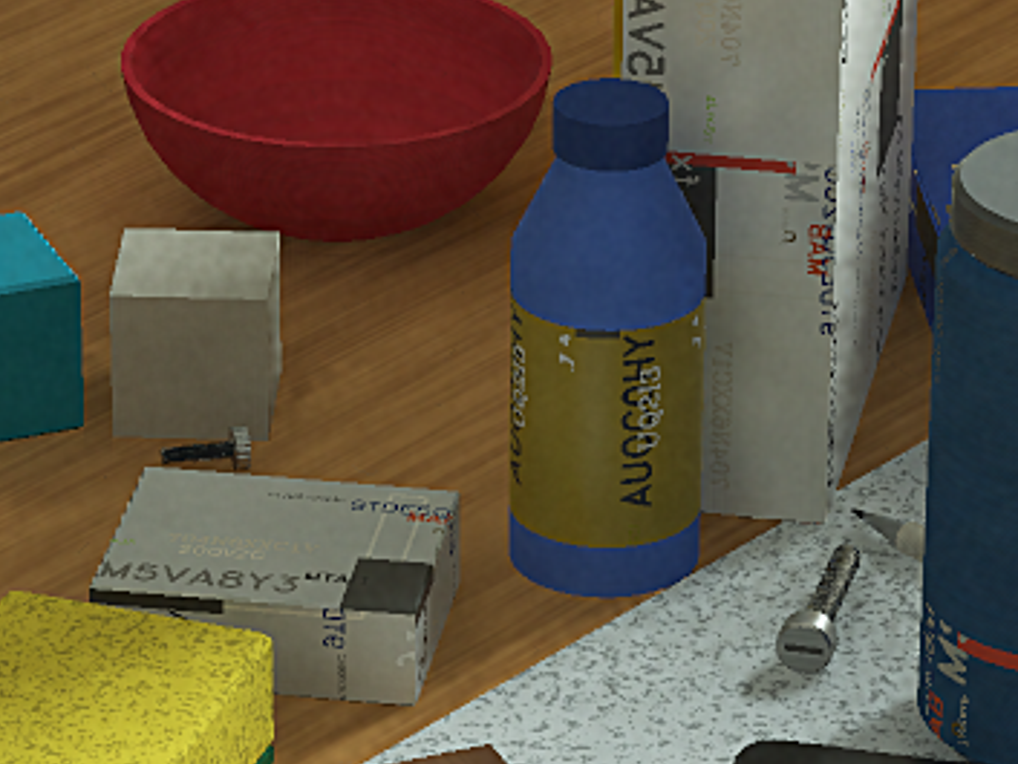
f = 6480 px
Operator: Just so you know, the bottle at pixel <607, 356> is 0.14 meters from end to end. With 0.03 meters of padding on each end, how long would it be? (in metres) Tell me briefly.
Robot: That would be 0.2 meters.
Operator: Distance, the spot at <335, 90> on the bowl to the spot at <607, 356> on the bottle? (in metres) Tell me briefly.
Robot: I get 0.31 meters.
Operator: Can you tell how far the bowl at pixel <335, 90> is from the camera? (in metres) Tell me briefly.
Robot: It's 1.99 meters away.
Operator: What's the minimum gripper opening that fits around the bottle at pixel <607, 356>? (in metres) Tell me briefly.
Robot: 0.05 meters wide.
